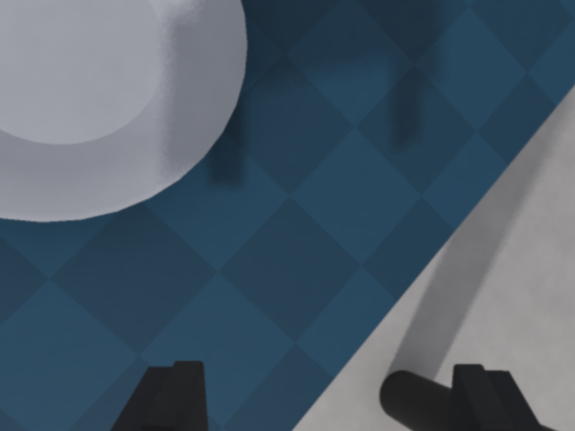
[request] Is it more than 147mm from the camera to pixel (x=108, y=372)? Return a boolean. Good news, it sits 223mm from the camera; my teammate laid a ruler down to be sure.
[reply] true
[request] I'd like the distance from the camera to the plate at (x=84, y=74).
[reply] 230mm
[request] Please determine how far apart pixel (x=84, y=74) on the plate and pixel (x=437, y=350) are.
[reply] 898mm
